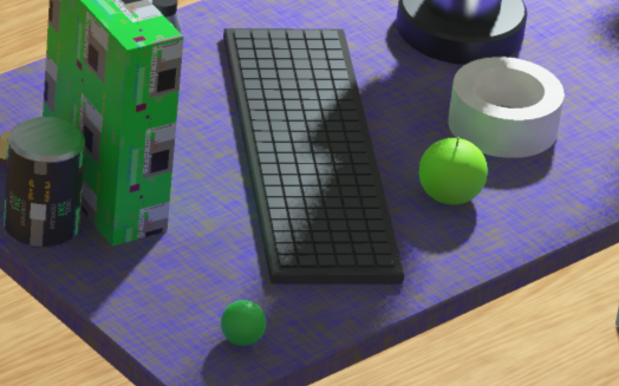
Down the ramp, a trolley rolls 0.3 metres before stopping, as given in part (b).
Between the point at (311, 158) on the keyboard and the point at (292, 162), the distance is 0.02 metres.
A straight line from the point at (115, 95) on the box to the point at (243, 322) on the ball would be 0.25 metres long.
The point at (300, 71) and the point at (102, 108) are 0.36 metres apart.
